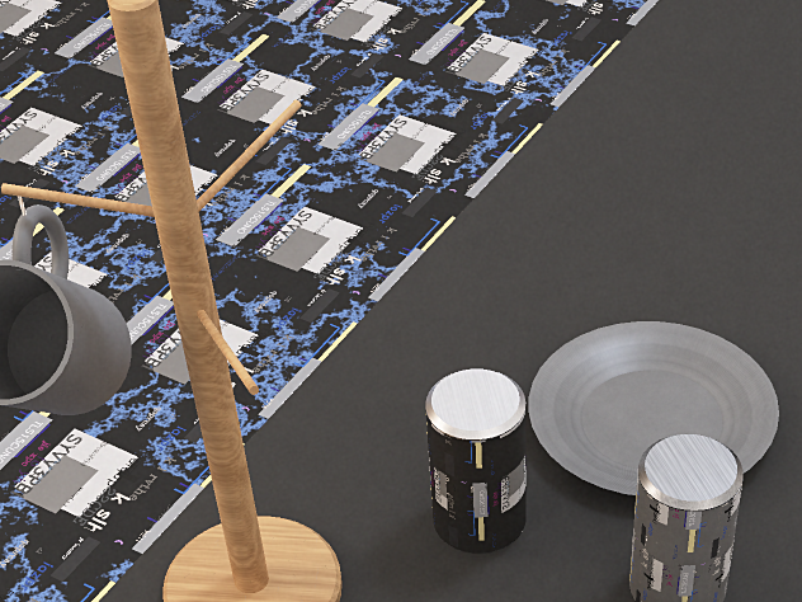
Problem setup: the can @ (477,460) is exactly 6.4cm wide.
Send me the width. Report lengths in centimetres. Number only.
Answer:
6.4
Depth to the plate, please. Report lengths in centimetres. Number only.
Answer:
122.3
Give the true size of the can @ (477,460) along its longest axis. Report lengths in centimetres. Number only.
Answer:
13
